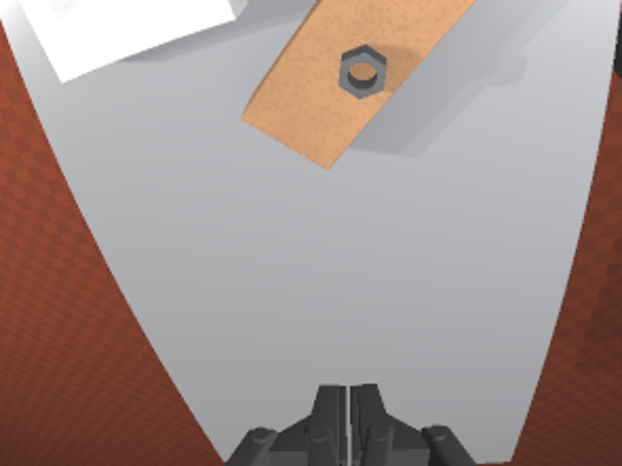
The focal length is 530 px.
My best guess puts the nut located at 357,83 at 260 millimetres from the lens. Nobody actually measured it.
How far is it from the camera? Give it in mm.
Approximately 374 millimetres.
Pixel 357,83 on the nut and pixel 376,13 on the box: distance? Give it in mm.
Around 53 millimetres, point to point.
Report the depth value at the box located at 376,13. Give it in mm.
345 millimetres.
